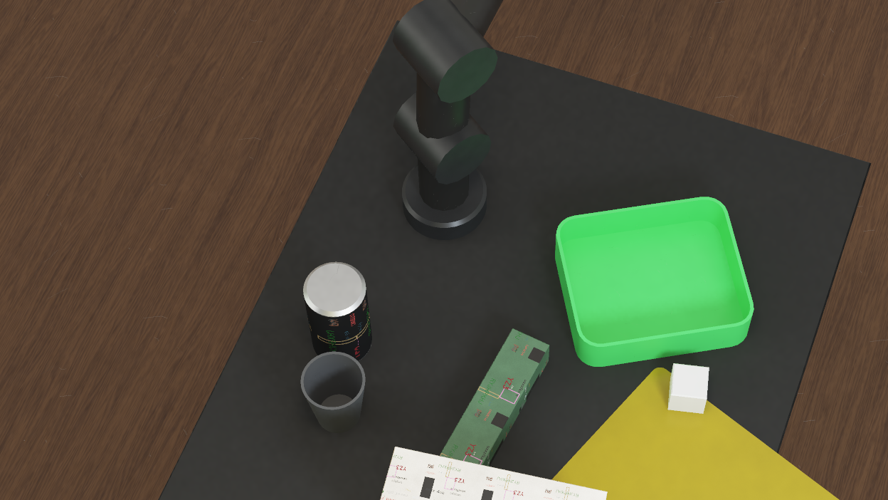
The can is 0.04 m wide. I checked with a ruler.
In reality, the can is 0.04 m wide.
